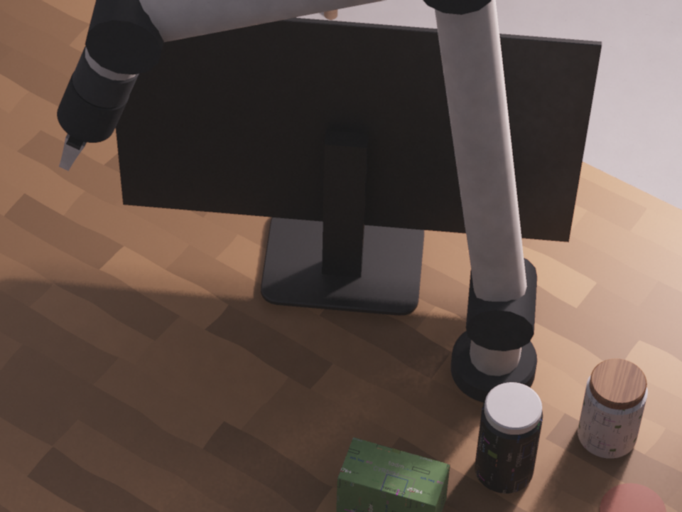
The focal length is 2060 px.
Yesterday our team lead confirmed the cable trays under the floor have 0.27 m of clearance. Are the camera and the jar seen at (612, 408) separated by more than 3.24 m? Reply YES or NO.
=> NO.
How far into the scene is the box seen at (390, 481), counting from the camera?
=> 2.57 m.
